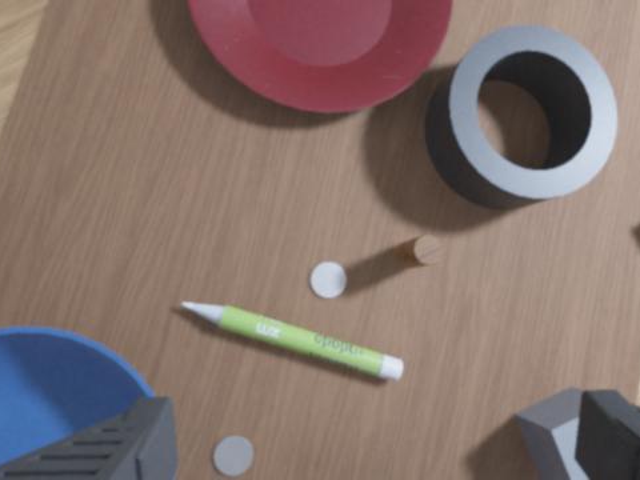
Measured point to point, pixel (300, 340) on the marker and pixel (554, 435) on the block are 6.2 inches apart.
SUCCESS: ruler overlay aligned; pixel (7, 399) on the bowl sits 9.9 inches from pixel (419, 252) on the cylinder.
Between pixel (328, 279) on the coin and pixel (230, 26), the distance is 6.8 inches.
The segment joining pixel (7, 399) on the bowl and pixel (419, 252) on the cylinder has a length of 9.9 inches.
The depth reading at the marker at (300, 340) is 12.8 inches.
